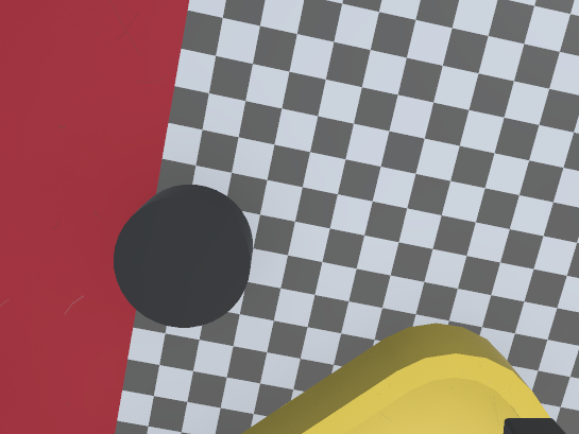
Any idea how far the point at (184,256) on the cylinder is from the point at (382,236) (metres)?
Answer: Roughly 0.067 m.
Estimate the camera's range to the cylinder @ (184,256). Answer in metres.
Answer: Roughly 0.194 m.
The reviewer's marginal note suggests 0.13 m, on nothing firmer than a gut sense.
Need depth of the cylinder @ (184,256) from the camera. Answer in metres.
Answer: Roughly 0.194 m.
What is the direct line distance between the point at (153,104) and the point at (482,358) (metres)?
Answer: Roughly 0.13 m.
